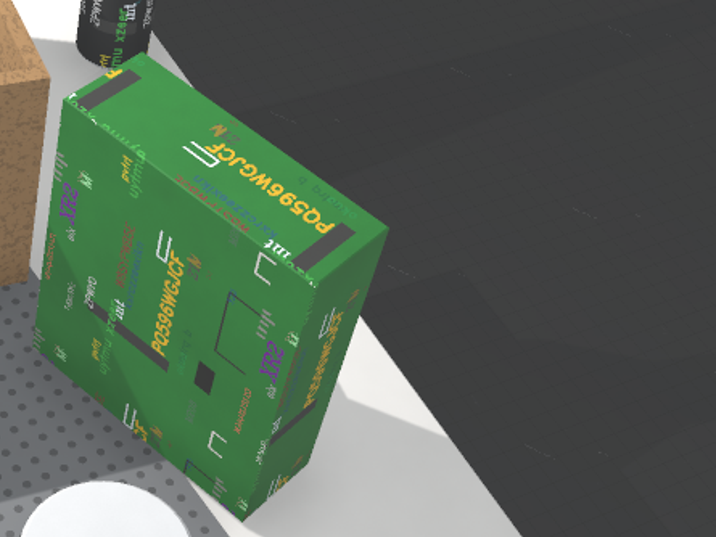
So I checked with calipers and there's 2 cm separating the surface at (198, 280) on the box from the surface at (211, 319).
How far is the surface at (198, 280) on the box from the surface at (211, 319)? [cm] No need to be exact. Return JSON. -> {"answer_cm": 2}
